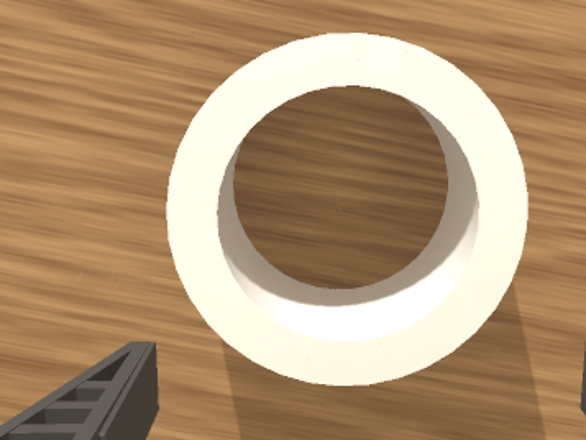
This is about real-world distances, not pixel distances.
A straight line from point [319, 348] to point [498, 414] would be 9.7cm long.
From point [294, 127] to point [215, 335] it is 8.2cm.
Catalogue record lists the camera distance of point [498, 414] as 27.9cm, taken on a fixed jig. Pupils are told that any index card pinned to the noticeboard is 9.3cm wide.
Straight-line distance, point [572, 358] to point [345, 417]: 8.8cm.
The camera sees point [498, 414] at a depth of 27.9cm.
